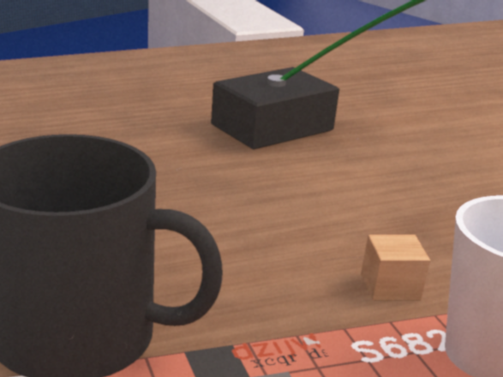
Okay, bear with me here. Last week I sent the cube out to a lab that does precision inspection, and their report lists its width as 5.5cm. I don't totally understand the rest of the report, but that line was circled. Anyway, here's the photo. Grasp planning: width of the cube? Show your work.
Physical span = 5.5 cm (as stated)
Answer: 5.5 cm
